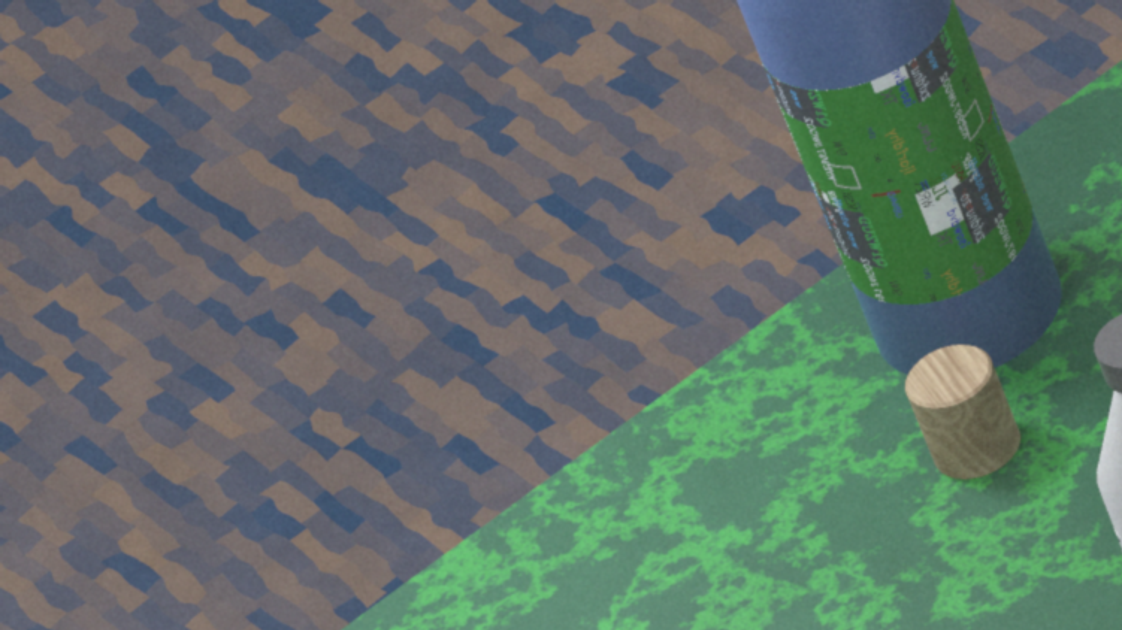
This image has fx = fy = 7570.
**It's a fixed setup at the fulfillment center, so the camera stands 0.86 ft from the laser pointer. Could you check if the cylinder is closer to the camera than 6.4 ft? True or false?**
false

